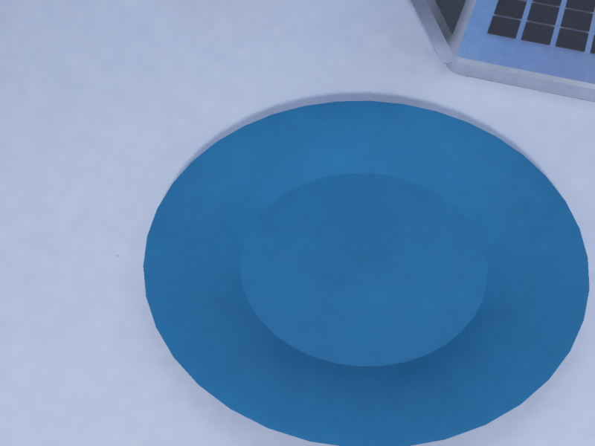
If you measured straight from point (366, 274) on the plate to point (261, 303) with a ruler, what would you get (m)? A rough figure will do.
0.05 metres
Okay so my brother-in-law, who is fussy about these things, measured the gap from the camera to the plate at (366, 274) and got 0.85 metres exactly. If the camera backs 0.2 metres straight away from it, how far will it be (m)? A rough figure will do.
1.05 metres
